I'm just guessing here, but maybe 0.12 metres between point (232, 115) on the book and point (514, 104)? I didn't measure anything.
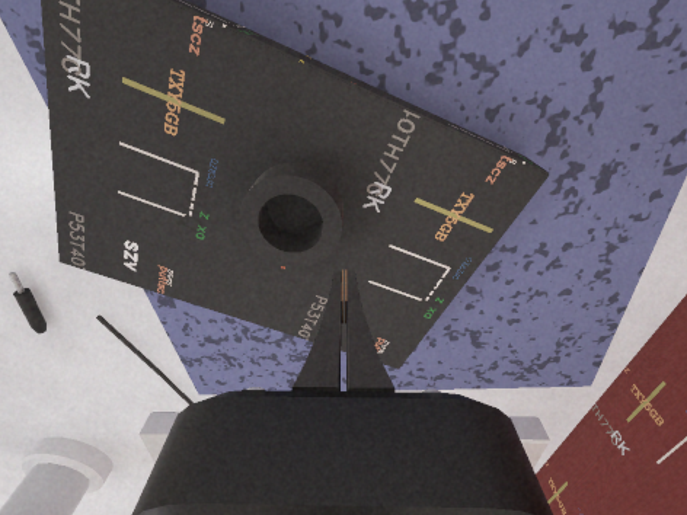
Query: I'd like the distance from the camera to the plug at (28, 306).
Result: 0.257 metres
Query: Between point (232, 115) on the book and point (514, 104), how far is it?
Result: 0.142 metres
